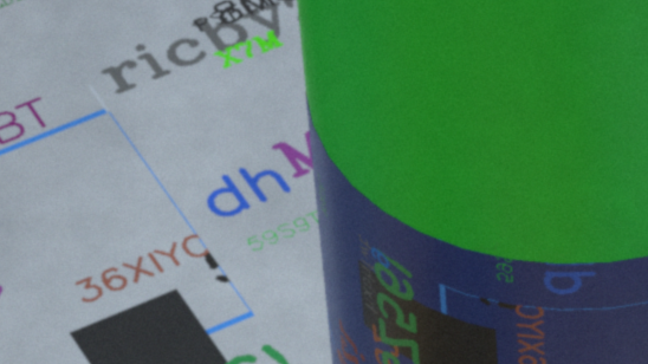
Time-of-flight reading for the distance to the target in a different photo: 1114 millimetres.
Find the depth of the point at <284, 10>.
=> Along the camera's viewing axis, the point at <284, 10> is 2322 millimetres out.
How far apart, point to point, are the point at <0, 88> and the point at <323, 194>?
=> The 3D distance between the point at <0, 88> and the point at <323, 194> comes to 1568 millimetres.
